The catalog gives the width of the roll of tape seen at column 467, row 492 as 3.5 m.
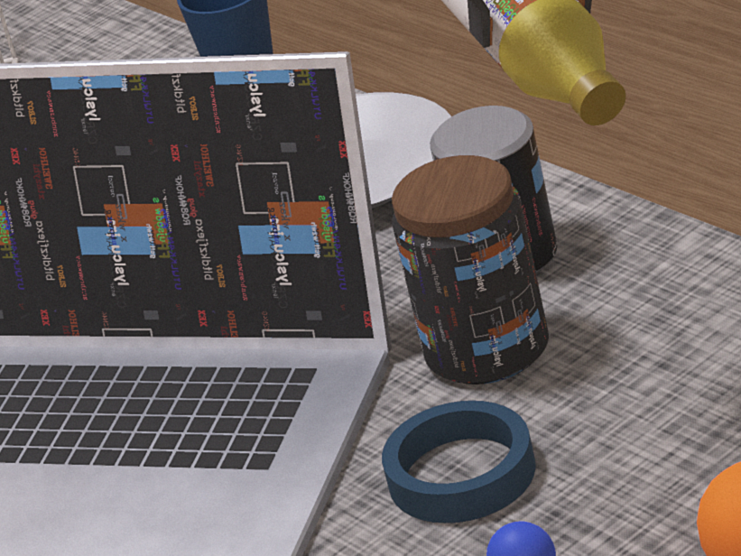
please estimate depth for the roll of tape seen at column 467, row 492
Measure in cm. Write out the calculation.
3.5 m can't be right, so I'll go by the picture.
Physical size ≈ 9.6 cm
Edges: (386, 480), (530, 443)
Apparent size = √((530 - 386)² + (480 - 443)²) = 149 px
Focal length ≈ 2870 px
Distance from the camera = focal length × physical size / apparent size = 2870 × 9.6 / 149 = 184.9 cm
